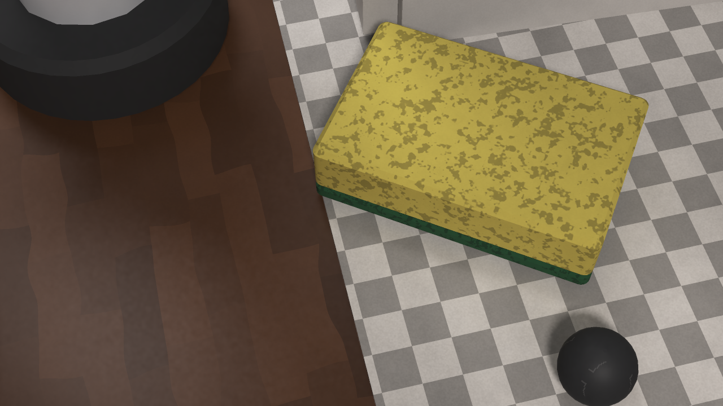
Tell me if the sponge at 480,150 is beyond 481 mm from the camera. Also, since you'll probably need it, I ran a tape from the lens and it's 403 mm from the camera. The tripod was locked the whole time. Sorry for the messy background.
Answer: no
